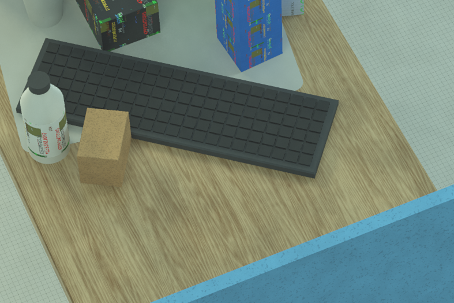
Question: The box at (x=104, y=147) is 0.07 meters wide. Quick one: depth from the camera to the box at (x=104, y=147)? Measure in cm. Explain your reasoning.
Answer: Physical size = 7.0 cm (given)
Edges: (79, 144), (129, 149)
Size in pixels = sqrt((129 - 79)^2 + (149 - 144)^2) = 50 px
Focal length ≈ 2270 px
Depth = focal length * physical size / size in pixels = 2270 * 7.0 / 50 = 317.8 cm
